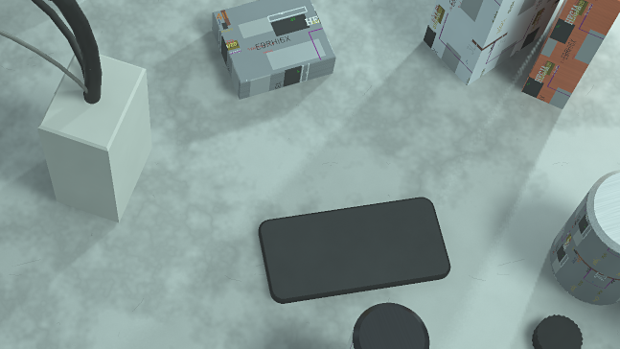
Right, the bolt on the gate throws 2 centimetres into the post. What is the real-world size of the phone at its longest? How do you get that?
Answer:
Depth ≈ 93.7 cm
Edges: (263, 263), (441, 236)
Apparent size = sqrt((441 - 263)^2 + (263 - 236)^2) = 180 px
Focal length ≈ 1130 px
True size = depth * apparent size / focal length = 93.7 * 180 / 1130 = 14.9 cm
